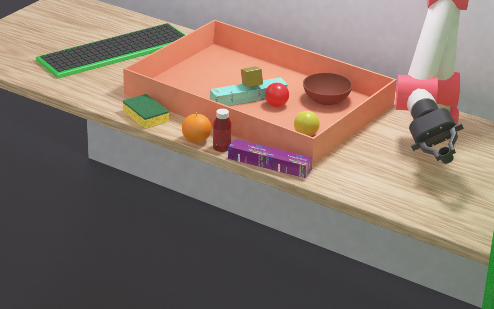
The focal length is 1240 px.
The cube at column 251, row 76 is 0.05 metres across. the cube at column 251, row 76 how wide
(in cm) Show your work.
Physical span ≈ 5.0 cm (from the question)
So the width is 5.0 cm.
